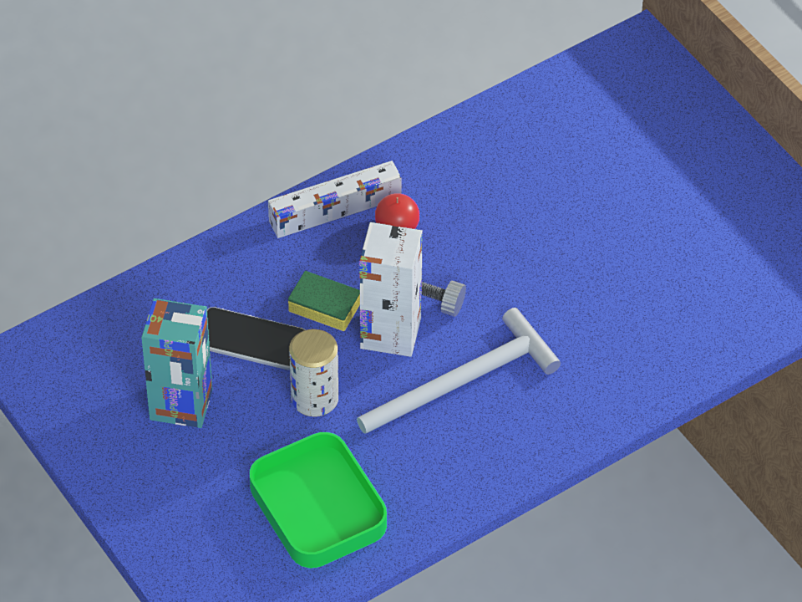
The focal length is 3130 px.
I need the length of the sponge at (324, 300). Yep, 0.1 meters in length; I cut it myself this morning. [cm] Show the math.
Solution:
True span ~ 10.0 cm (your figure)
There's nothing to calculate: the length is 10.0 cm.
